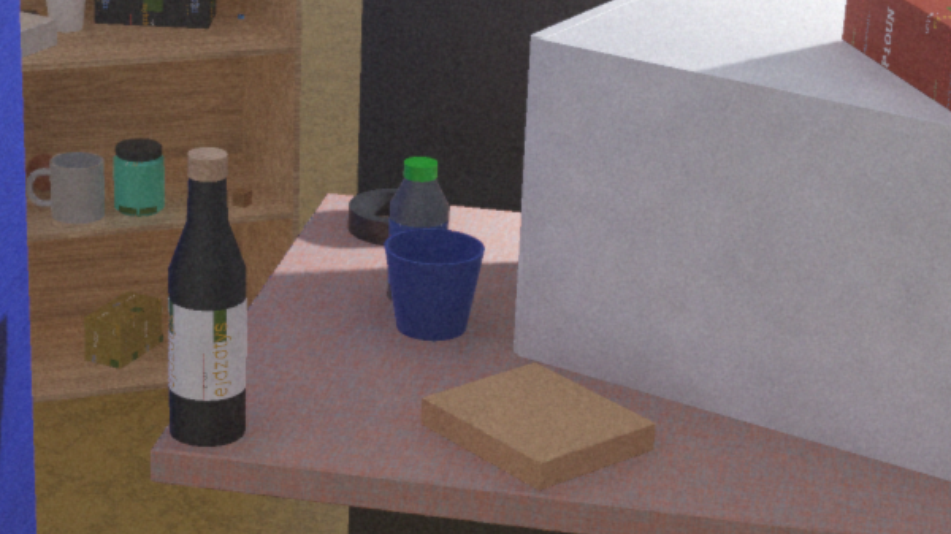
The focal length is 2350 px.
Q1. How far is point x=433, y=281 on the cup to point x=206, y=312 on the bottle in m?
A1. 0.28 m

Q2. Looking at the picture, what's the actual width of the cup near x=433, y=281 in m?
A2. 0.07 m

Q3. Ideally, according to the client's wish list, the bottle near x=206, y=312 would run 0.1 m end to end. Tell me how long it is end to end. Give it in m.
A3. 0.24 m

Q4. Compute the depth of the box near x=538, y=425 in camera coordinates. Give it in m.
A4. 1.83 m

